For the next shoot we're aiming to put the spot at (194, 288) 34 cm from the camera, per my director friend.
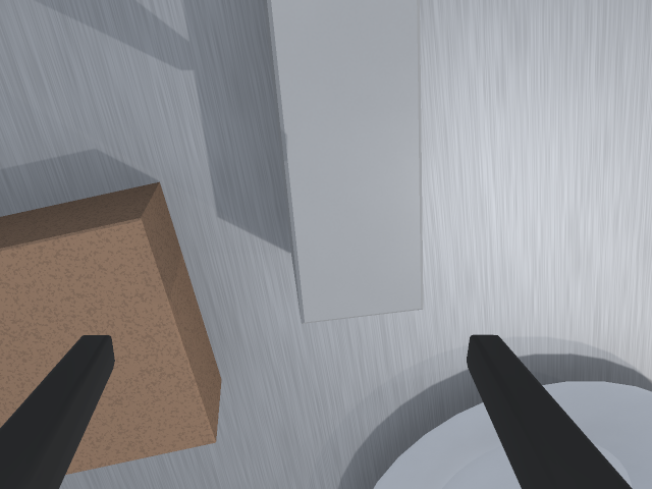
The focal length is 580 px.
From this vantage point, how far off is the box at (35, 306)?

20.9 cm

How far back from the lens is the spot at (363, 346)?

28.7 cm

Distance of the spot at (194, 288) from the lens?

26.4 cm

